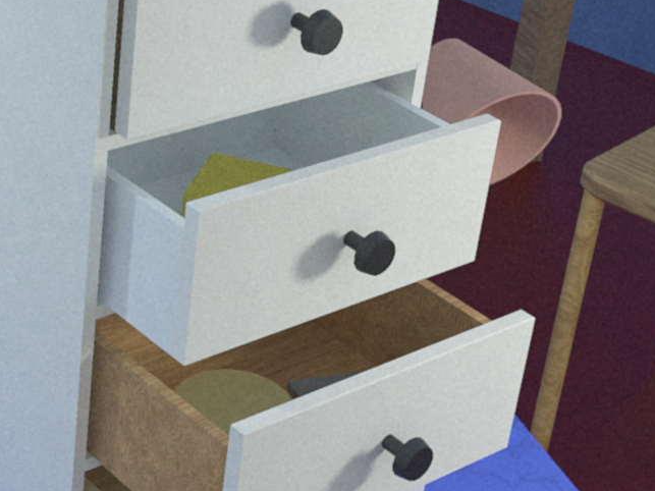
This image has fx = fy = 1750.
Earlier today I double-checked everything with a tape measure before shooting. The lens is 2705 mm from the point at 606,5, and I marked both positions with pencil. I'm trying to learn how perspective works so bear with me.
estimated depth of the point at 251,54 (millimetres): 739
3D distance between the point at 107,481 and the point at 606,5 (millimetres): 1933
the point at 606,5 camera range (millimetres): 2705
